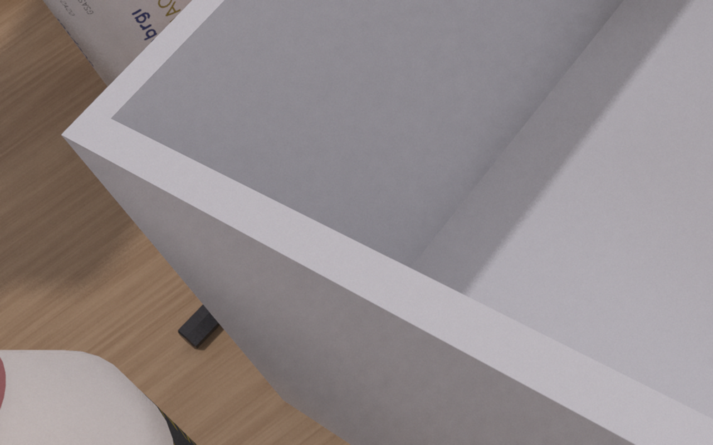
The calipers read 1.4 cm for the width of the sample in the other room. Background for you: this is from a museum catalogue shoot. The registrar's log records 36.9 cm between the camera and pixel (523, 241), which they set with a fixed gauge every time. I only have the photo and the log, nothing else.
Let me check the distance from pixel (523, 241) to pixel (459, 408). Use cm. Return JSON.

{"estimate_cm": 15.5}

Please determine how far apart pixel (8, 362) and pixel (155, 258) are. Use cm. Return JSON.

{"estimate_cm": 19.5}

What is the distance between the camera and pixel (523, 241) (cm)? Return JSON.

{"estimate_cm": 36.9}

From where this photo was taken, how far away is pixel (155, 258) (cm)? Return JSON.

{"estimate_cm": 42.9}

